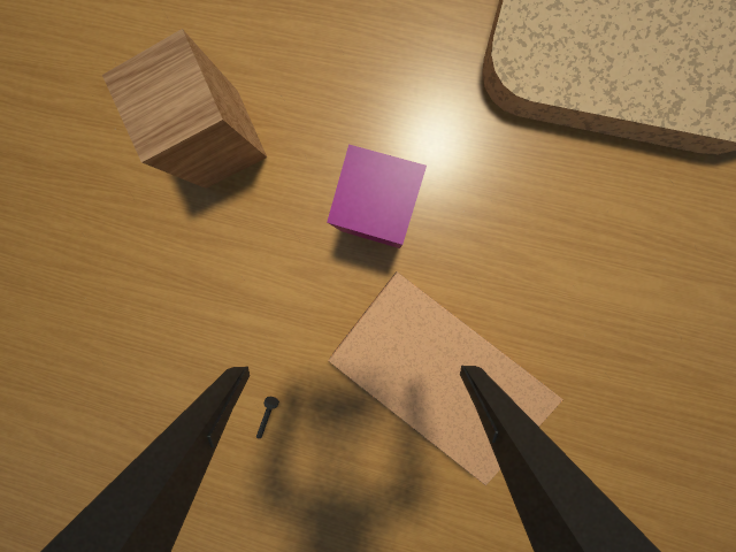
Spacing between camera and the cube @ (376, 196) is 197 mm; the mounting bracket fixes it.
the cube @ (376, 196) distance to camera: 197 mm
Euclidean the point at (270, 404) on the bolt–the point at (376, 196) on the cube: 219 mm
